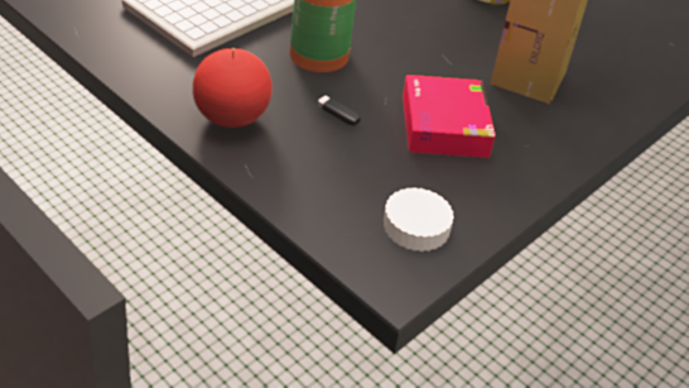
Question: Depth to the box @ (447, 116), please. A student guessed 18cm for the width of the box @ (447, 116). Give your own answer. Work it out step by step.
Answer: True span ≈ 8.2 cm
Opposite edges: (405, 113), (490, 119)
Span in pixels = sqrt((490 - 405)^2 + (119 - 113)^2) = 85 px
Focal length ≈ 910 px
Distance = focal length * true span / span in pixels = 910 * 8.2 / 85 = 87.8 cm
